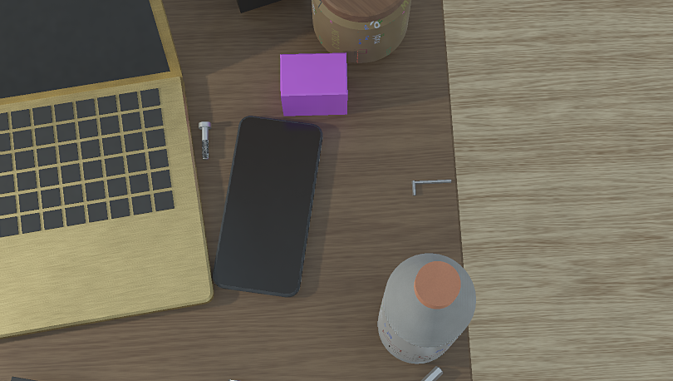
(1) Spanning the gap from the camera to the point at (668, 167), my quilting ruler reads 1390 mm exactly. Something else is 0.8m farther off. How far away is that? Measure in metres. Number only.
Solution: 2.19
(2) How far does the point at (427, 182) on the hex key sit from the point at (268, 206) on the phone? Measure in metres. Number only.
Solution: 0.105
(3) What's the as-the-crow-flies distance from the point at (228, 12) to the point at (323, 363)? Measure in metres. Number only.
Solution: 0.249
